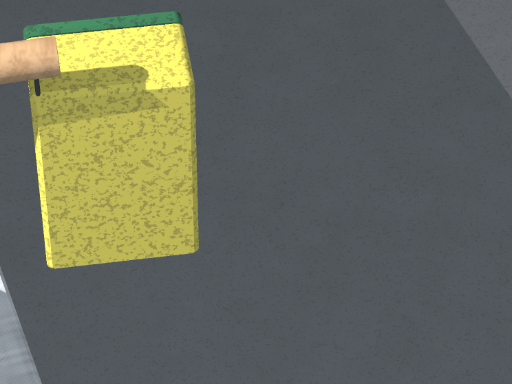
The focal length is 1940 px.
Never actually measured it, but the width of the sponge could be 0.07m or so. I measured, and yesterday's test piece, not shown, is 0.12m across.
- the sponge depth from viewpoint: 0.68m
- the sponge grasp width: 0.06m
